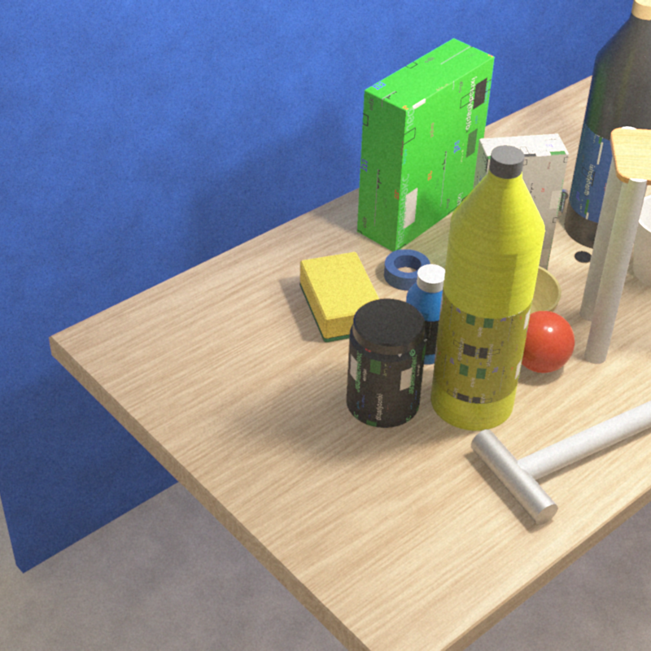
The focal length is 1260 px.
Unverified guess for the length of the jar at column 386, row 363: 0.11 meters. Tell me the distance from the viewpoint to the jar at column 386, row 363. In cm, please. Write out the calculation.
Real size ≈ 13.1 cm
Opposite edges: (383, 427), (389, 299)
Apparent size = sqrt((389 - 383)^2 + (427 - 299)^2) = 128 px
Distance from the camera = focal length * real size / apparent size = 1260 * 13.1 / 128 = 129.0 cm
